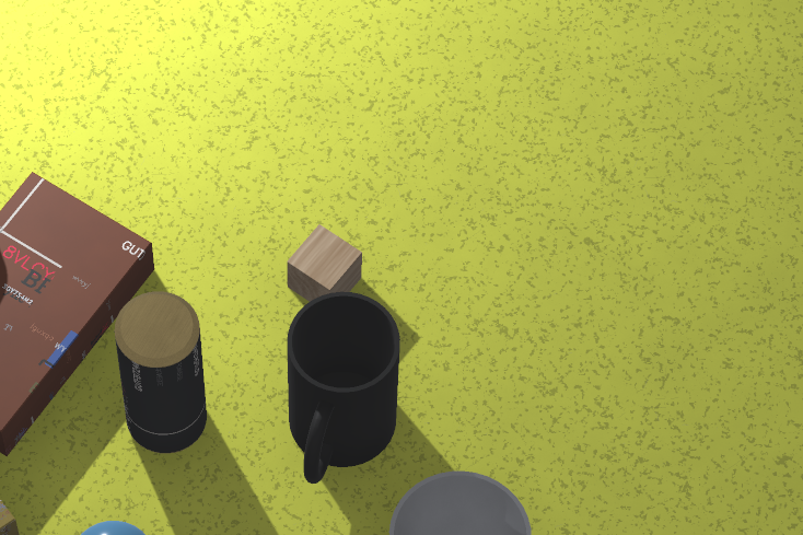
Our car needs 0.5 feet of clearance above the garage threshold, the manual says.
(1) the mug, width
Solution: around 0.2 feet
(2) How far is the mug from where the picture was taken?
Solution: around 6.5 feet
